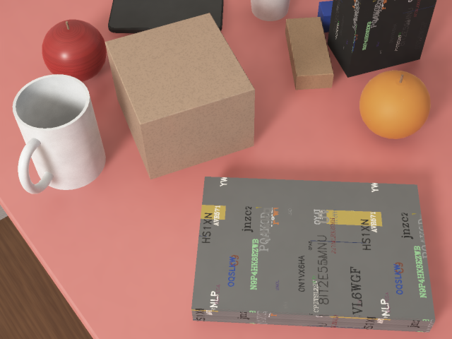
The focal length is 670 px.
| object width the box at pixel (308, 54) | 1.8 inches |
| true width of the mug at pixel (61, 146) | 2.9 inches |
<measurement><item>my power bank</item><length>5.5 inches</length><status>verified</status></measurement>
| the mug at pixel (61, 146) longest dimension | 4.8 inches |
